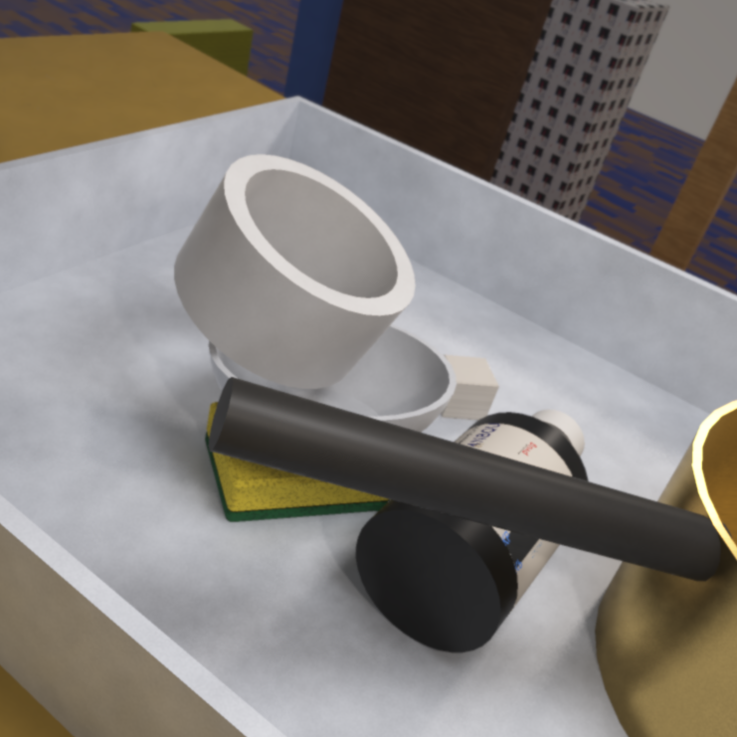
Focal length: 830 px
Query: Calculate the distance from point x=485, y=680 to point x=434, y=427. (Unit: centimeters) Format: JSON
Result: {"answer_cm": 15.2}
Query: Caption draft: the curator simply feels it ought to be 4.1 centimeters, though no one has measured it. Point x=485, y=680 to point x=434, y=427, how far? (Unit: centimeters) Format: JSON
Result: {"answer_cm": 15.2}
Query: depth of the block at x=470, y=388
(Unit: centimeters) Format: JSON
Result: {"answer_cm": 44.1}
